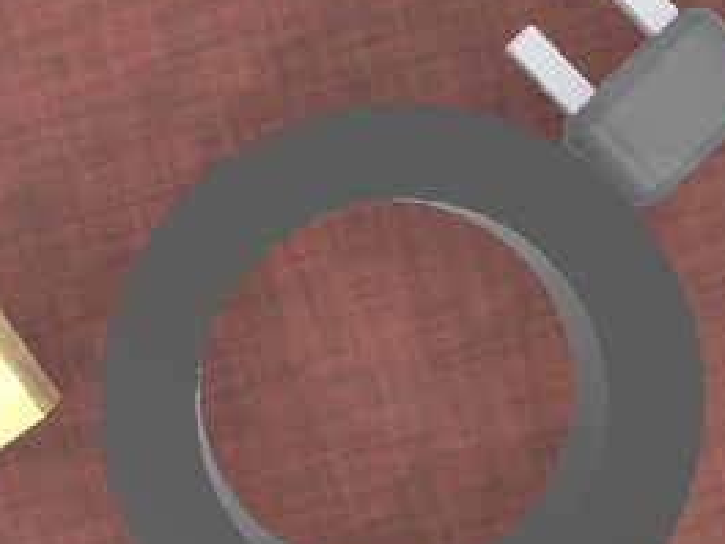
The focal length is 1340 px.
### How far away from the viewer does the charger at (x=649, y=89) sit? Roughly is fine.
About 0.26 meters.

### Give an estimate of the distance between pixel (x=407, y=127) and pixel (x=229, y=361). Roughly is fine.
About 0.06 meters.

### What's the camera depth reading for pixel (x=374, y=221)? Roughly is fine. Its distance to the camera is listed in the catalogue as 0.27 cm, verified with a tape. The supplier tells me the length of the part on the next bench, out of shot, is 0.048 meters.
That 0.27 cm doesn't fit this picture. I'd estimate 0.27 meters.

